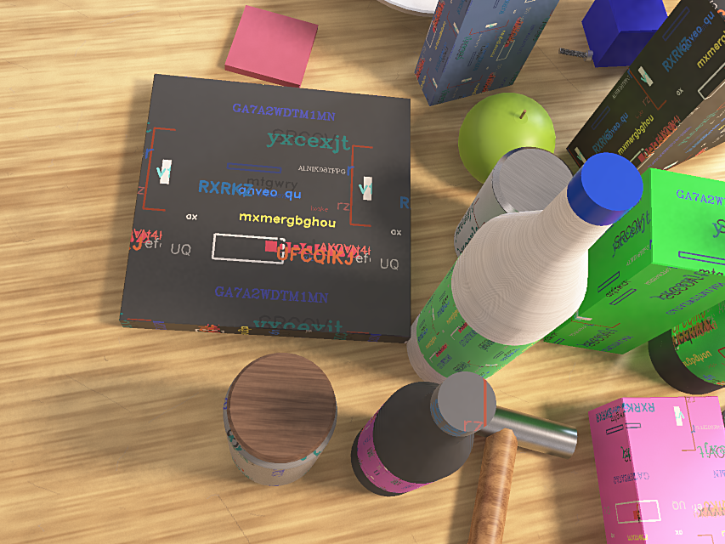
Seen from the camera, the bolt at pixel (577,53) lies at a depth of 74.1 cm.
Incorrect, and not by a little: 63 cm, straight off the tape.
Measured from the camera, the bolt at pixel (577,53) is 63 cm away.
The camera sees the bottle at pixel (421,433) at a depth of 34.9 cm.
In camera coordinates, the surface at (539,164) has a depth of 47.1 cm.
